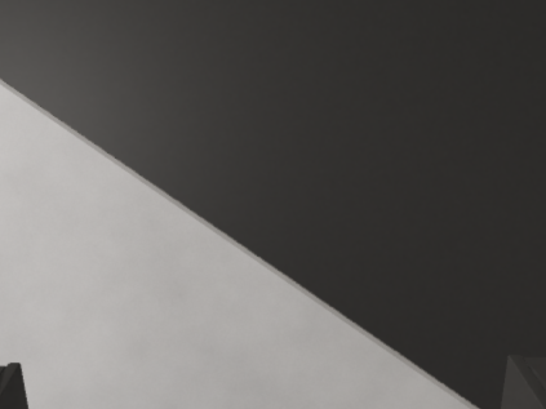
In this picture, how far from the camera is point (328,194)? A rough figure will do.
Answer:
42 inches.
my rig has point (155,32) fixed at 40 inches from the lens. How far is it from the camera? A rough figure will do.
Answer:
40 inches.
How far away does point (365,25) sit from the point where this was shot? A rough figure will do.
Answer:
40 inches.
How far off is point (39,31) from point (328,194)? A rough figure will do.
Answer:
20 inches.
